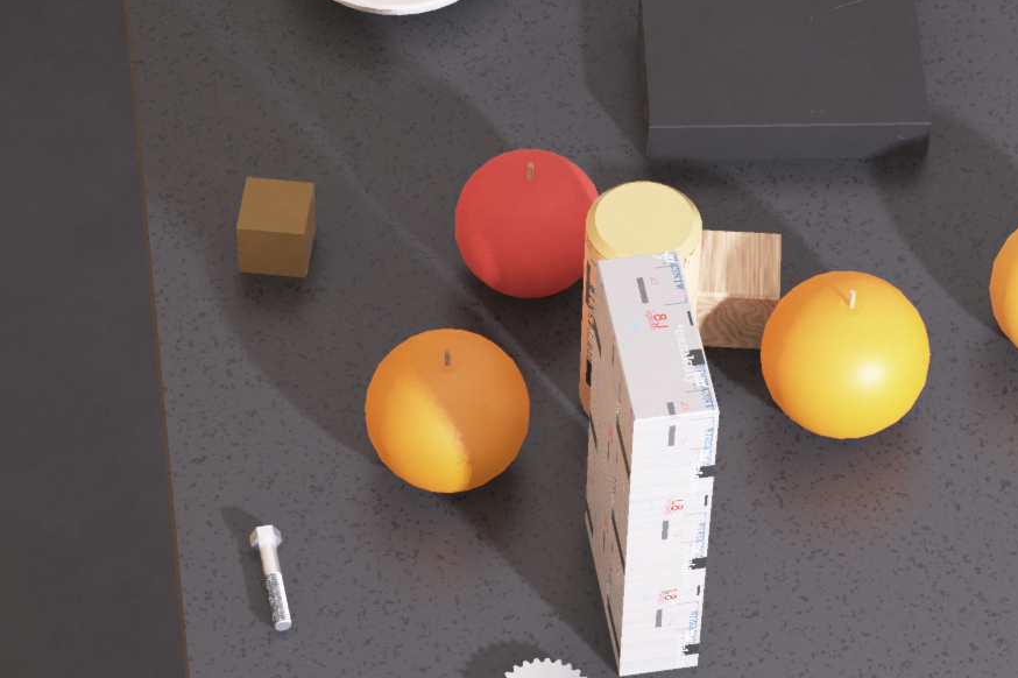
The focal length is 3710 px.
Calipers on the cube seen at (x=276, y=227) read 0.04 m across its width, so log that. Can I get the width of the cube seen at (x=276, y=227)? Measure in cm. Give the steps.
Actual size ≈ 4.0 cm (your figure)
So the width is 4.0 cm.
